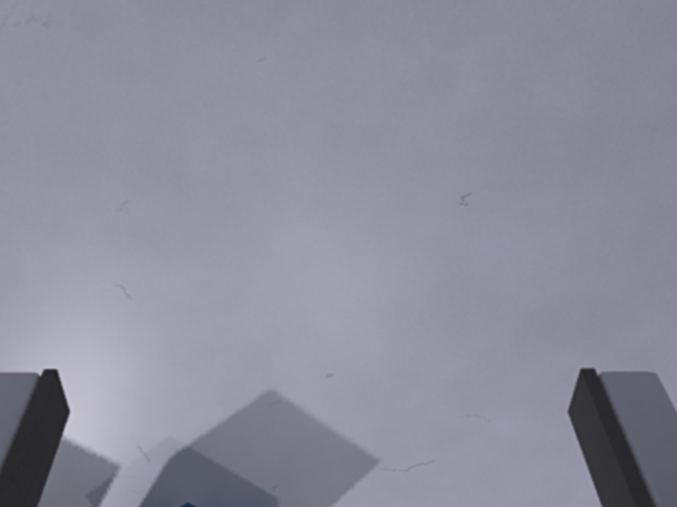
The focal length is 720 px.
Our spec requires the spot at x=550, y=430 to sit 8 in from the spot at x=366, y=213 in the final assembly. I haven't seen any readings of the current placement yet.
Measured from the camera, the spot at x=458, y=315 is 8 in away.
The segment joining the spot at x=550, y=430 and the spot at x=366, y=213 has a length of 4 in.
